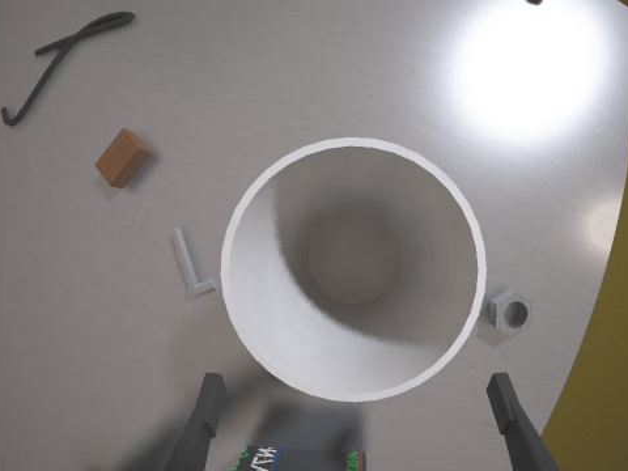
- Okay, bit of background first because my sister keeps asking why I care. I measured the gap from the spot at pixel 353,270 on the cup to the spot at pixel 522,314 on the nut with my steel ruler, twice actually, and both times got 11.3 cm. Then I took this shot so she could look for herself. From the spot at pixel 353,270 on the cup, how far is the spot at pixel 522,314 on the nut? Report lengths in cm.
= 11.3
